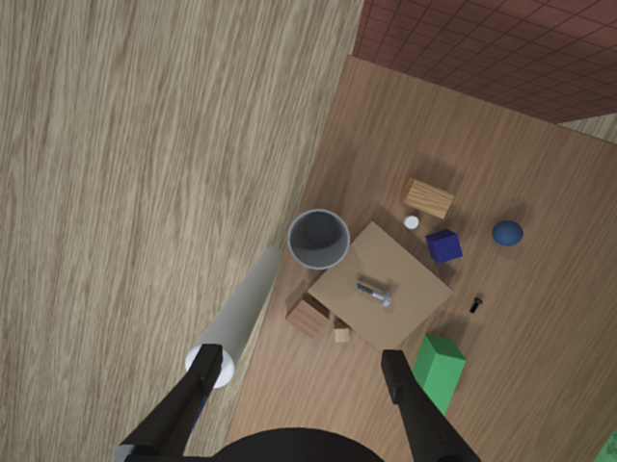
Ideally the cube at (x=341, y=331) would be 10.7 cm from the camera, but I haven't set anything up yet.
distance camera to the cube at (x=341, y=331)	49.5 cm
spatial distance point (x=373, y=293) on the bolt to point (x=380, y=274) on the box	3.2 cm
